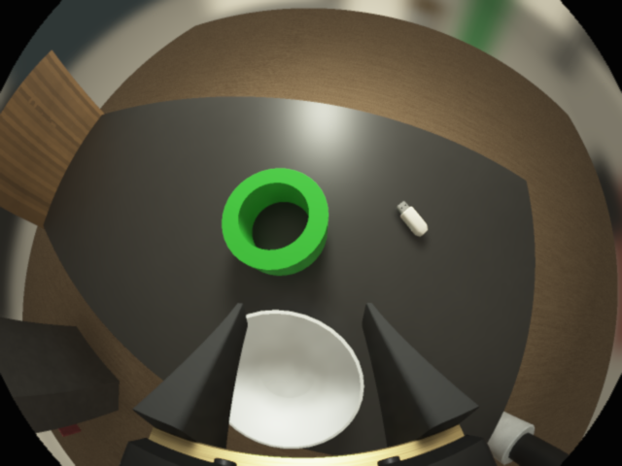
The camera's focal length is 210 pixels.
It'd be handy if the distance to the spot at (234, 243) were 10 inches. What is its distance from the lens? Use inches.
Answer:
8.1 inches.
